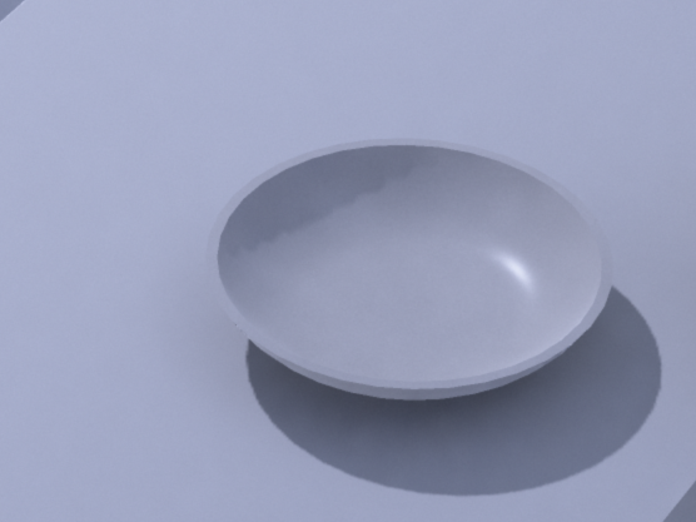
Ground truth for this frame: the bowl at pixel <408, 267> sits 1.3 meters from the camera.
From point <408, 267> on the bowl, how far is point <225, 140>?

~0.07 meters

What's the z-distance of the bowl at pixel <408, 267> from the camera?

1.3 meters

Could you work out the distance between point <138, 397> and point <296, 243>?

~0.07 meters

